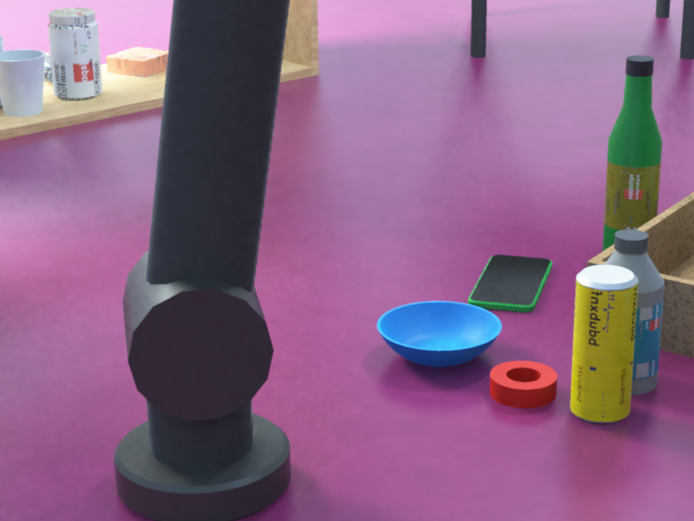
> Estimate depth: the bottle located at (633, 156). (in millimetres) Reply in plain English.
About 1584 mm from the camera.
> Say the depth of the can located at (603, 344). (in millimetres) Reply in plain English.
The can located at (603, 344) sits about 1230 mm away.
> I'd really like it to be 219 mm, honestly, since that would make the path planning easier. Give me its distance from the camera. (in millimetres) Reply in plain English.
Its depth is about 1230 mm.
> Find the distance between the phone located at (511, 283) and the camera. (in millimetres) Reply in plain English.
I'd estimate 1557 mm.
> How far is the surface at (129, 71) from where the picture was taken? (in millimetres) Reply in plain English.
About 2454 mm.
